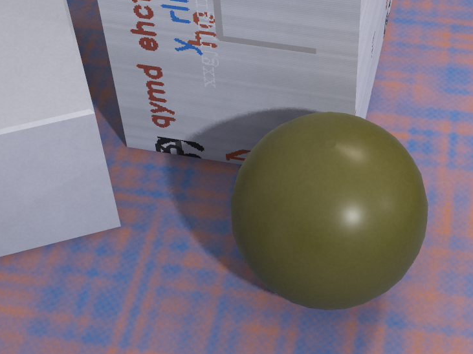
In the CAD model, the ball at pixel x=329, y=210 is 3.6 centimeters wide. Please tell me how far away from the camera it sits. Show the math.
Physical size = 3.6 cm (your figure)
Opposite edges: (243, 257), (415, 164)
Size in pixels = √((415 − 243)² + (257 − 164)²) = 196 px
Focal length ≈ 960 px
Depth = focal length × physical size / size in pixels = 960 × 3.6 / 196 = 17.6 cm
